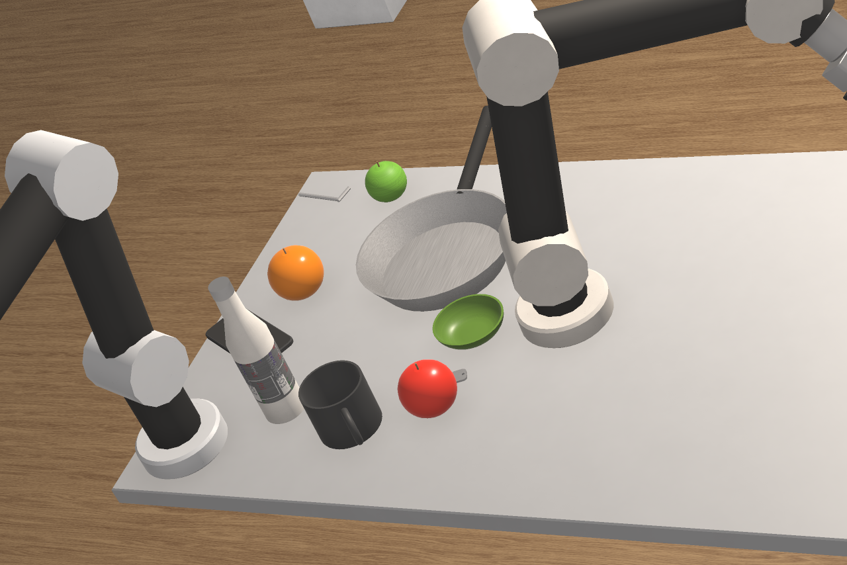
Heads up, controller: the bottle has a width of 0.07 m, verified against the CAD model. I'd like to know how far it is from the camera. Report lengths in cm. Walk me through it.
Actual size ≈ 7.0 cm (given)
Edge pixels: (234, 359), (273, 338)
Size in pixels = √((273 − 234)² + (359 − 338)²) = 44 px
Focal length ≈ 1750 px
Distance = focal length × actual size / size in pixels = 1750 × 7.0 / 44 = 278.4 cm
